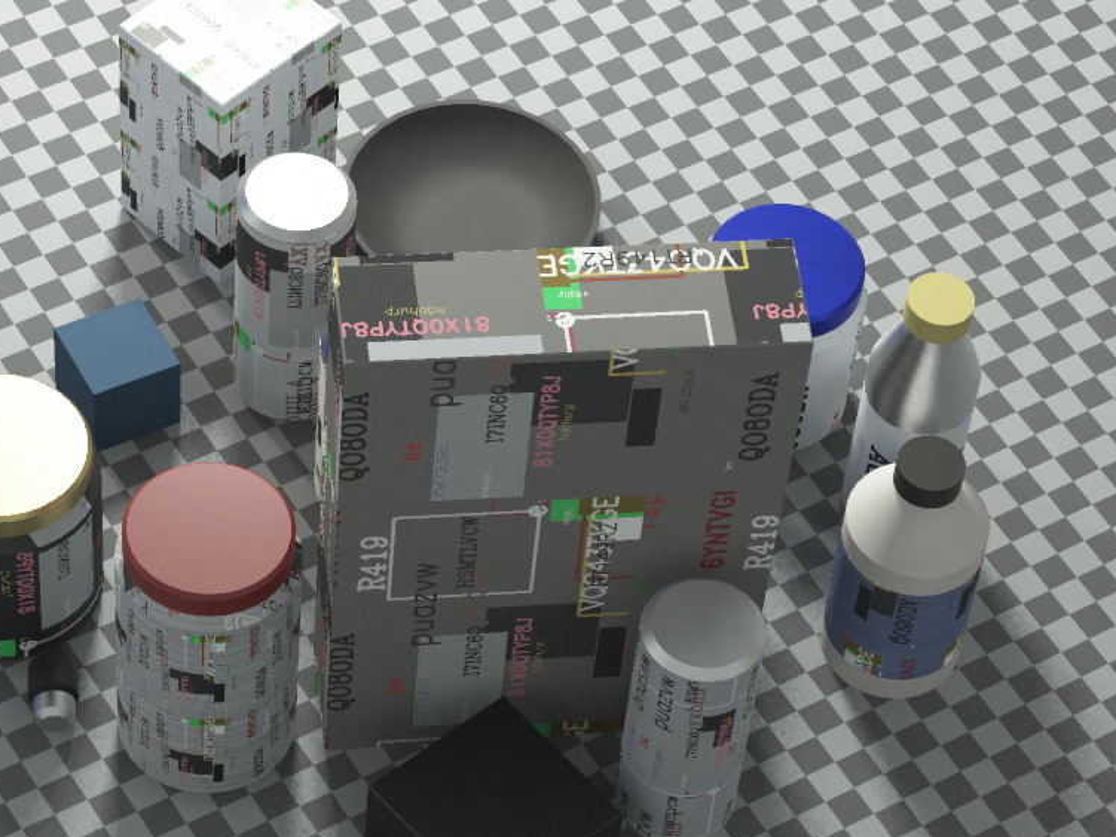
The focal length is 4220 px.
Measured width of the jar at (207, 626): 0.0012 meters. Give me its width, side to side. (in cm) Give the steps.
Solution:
0.0012 meters can't be right, so I'll go by the picture.
Distance: about 175.9 cm
Edge pixels: (116, 627), (299, 627)
Apparent size = 299 - 116 = 183 px
Real size = distance * apparent size / focal length = 175.9 * 183 / 4220 = 7.6 cm
